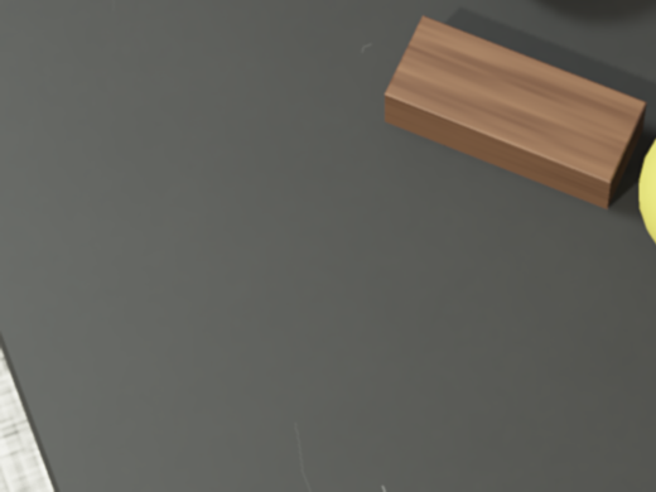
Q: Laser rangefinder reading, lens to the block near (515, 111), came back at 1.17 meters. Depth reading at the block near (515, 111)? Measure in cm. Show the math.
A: Depth = 117.0 cm (as stated)
No estimate is needed, so the answer is 117.0 cm.
